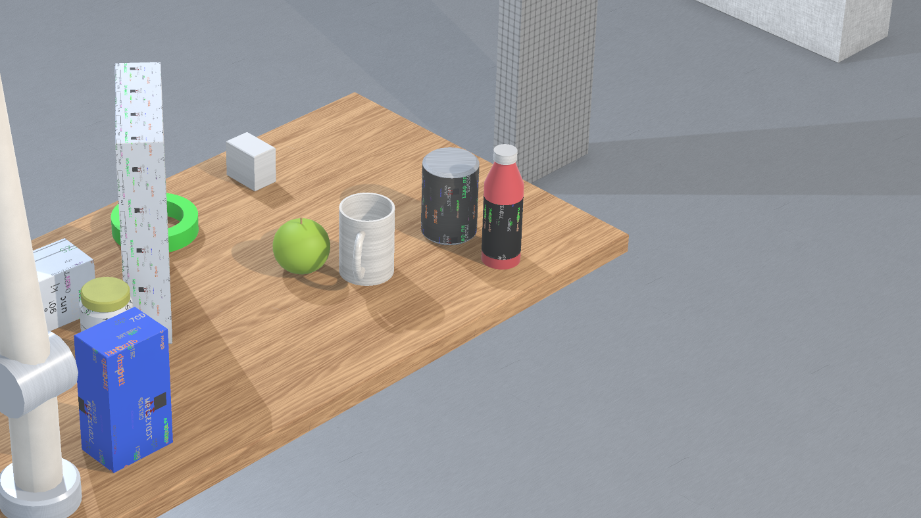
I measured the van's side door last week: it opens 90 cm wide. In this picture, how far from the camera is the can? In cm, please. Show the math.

Real size ≈ 12.7 cm
Edges: (447, 245), (451, 147)
Size in pixels = √((451 - 447)² + (245 - 147)²) = 98 px
Focal length ≈ 2470 px
Depth = focal length × real size / size in pixels = 2470 × 12.7 / 98 = 320.1 cm
